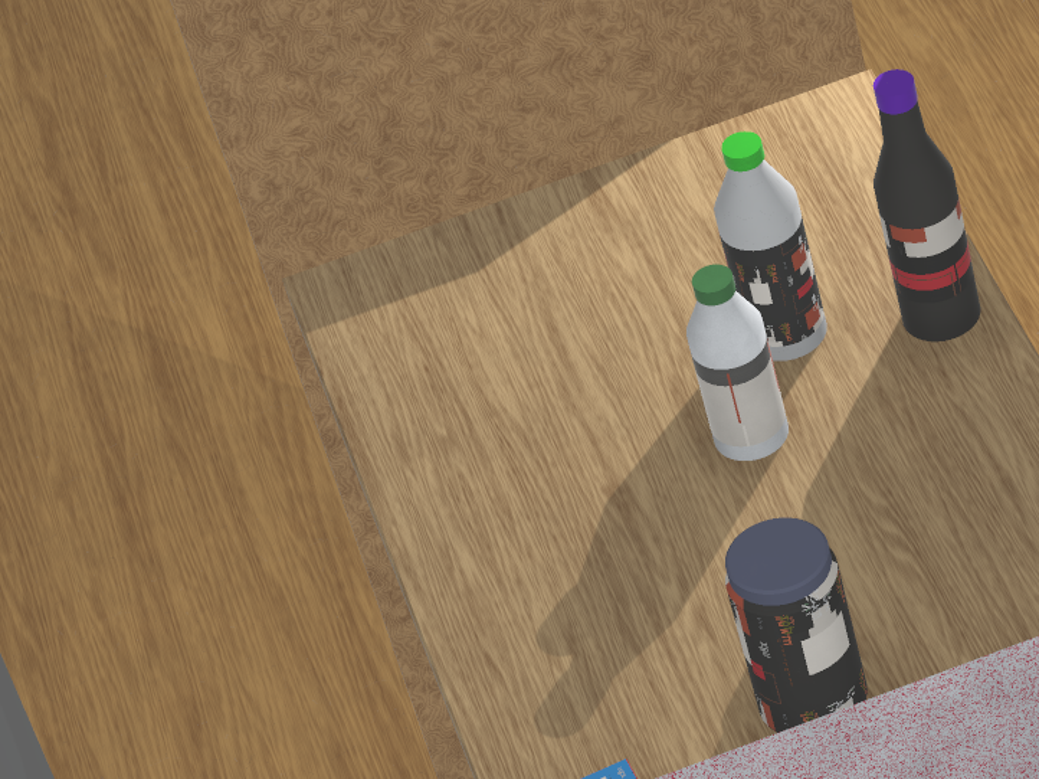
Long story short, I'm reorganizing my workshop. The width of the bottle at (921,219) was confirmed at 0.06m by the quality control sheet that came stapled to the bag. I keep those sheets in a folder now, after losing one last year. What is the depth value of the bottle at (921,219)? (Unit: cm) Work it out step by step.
Physical size = 6.0 cm (from the question)
Edge pixels: (879, 213), (958, 197)
Size in pixels = sqrt((958 - 879)^2 + (213 - 197)^2) = 81 px
Focal length: about 4450 px
Depth = focal length * physical size / size in pixels = 4450 * 6.0 / 81 = 329.6 cm
